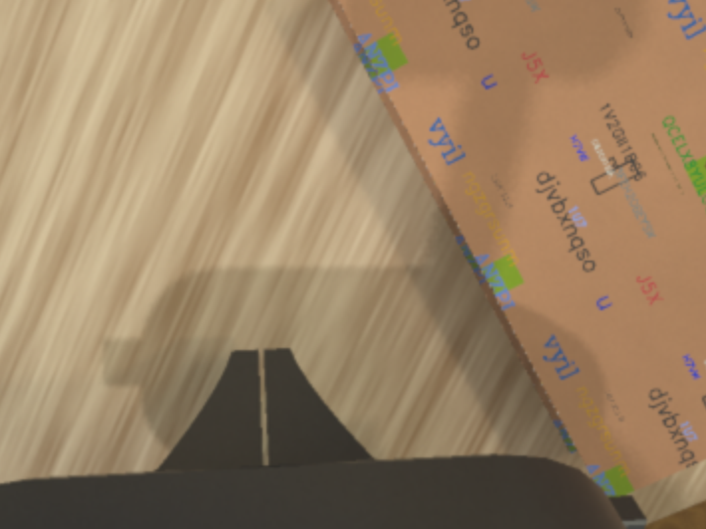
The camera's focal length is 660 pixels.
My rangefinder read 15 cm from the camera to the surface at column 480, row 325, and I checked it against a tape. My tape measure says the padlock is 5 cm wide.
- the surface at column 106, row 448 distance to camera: 15 cm
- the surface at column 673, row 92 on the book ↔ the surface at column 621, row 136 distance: 1 cm
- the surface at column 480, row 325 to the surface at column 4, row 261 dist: 11 cm
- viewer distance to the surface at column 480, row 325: 15 cm
